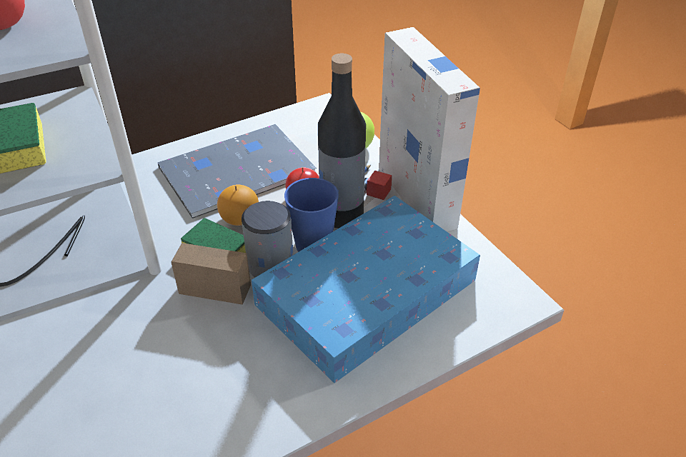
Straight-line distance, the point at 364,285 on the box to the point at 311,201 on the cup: 19.6 cm.
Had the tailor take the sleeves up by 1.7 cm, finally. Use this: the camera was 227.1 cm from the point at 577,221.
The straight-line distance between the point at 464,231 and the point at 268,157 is 39.7 cm.
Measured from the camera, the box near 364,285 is 99.1 cm away.
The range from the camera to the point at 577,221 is 227.1 cm.
